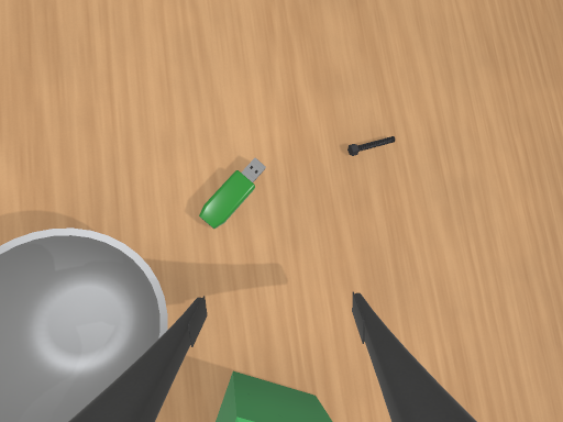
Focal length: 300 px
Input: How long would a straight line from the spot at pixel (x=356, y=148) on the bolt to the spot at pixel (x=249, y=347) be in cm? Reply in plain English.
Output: Approximately 12.7 centimetres.
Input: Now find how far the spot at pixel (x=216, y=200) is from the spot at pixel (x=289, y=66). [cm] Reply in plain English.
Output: Somewhere around 9.7 centimetres.
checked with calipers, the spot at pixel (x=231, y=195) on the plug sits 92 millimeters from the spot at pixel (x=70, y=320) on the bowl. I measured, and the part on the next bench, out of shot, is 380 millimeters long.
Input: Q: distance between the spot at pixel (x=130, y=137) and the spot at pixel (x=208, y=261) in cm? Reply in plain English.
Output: Straight line: 7.6 centimetres.
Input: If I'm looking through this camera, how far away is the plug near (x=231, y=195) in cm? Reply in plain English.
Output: Depth: 15.1 centimetres.
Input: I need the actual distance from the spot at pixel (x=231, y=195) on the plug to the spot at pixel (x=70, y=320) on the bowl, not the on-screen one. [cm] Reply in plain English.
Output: I get 9.2 centimetres.
